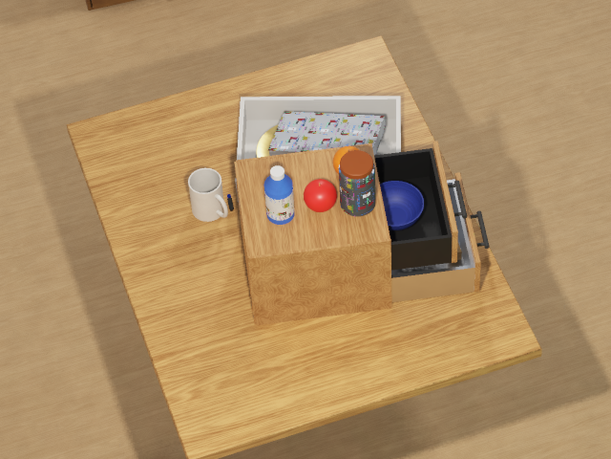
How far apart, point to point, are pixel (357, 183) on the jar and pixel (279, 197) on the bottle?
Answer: ~17 cm
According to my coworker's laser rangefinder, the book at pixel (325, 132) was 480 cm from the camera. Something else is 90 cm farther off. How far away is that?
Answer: 570 cm
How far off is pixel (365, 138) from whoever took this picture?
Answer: ~476 cm
